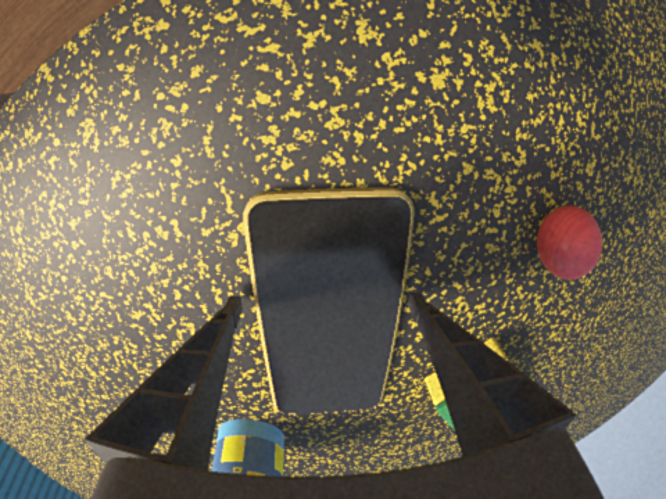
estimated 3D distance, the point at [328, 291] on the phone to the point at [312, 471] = 0.241 m.
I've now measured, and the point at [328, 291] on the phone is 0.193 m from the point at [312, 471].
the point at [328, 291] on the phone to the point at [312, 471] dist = 0.193 m.
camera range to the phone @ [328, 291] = 0.115 m.
